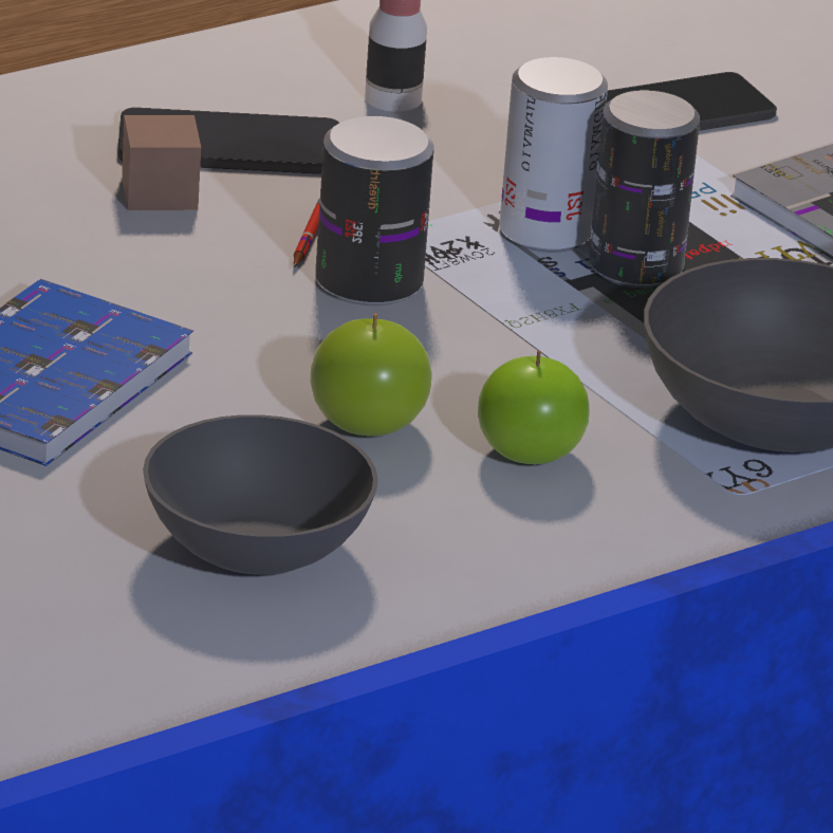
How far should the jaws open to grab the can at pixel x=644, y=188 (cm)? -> 7 centimeters
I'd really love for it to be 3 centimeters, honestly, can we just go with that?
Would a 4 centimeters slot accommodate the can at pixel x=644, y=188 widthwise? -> No
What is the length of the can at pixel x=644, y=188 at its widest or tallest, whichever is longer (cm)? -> 13 centimeters
